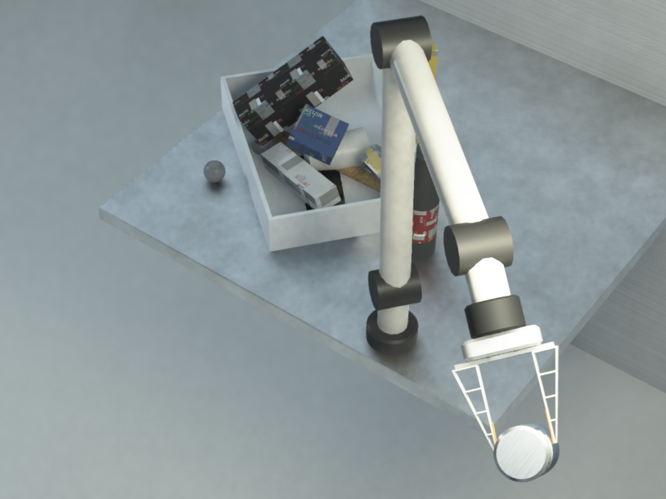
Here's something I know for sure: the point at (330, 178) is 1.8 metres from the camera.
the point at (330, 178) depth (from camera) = 1.8 metres
